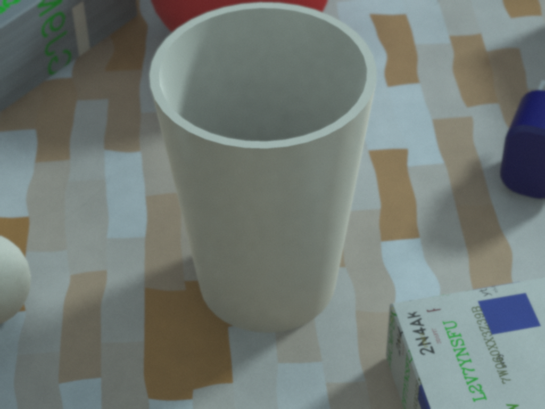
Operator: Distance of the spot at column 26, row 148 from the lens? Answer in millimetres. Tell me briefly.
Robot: 533 mm.
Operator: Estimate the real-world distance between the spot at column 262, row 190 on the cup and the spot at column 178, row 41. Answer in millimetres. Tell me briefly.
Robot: Close to 60 mm.
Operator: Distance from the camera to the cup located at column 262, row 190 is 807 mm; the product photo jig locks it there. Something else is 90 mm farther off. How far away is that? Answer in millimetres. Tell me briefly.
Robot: That comes to 897 mm.
